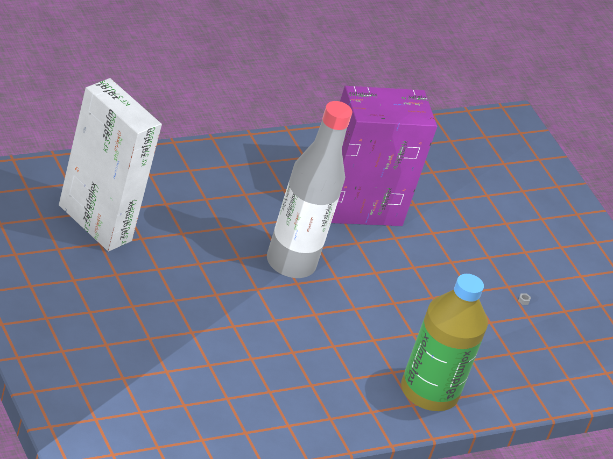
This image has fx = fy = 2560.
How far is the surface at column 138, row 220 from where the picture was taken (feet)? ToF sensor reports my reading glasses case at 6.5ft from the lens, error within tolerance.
About 9.7ft
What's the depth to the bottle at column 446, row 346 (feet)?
About 9.1ft
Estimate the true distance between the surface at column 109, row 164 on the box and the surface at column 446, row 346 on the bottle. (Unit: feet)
About 1.4ft
